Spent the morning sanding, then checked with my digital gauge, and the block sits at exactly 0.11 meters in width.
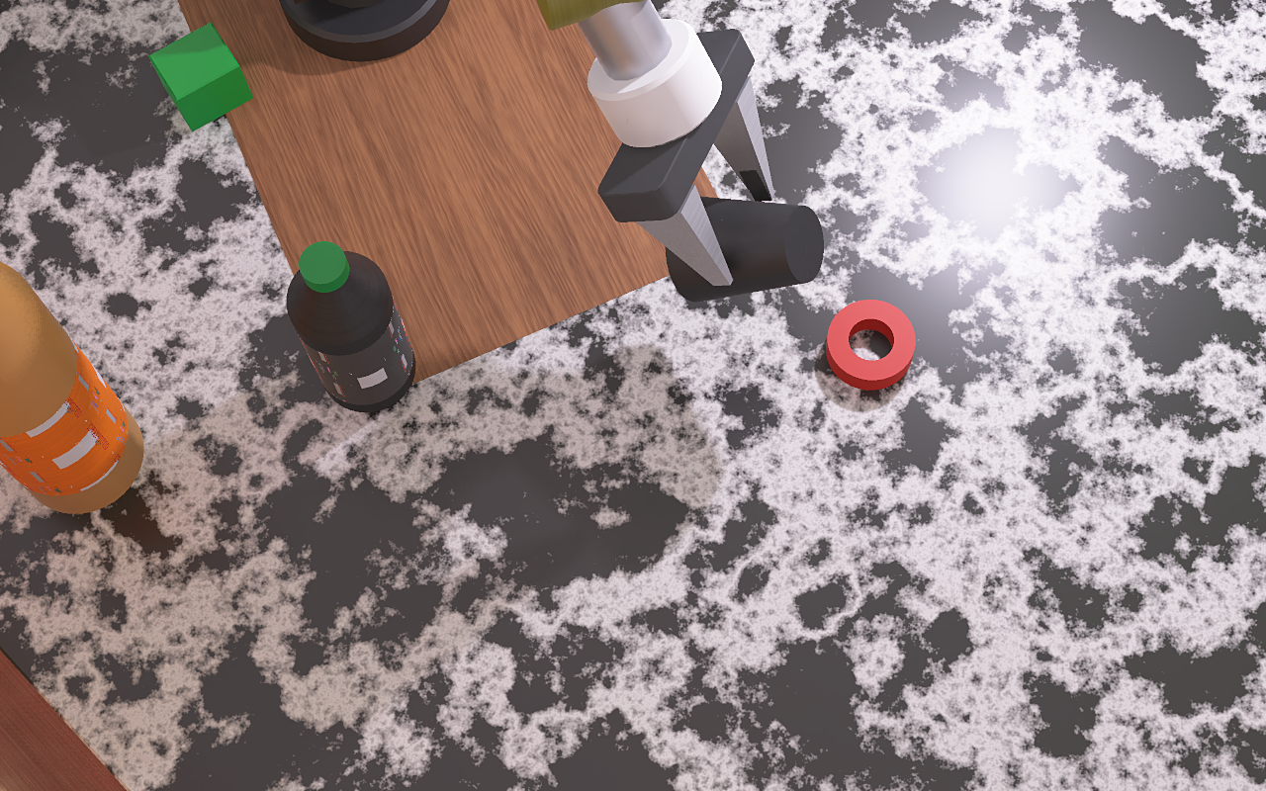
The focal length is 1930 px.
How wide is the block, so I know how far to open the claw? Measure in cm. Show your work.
True size = 11.0 cm (your figure)
There's nothing to calculate: the width is 11.0 cm.
